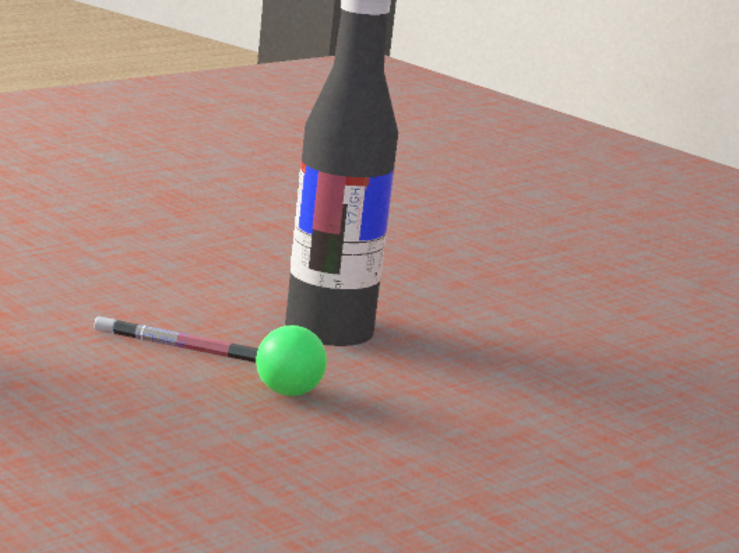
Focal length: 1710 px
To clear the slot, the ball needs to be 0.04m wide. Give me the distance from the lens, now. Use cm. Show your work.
True size ≈ 4.2 cm
Edge pixels: (266, 385), (316, 336)
Size in pixels = sqrt((316 - 266)^2 + (385 - 336)^2) = 70 px
Distance from the camera = focal length * true size / size in pixels = 1710 * 4.2 / 70 = 102.6 cm
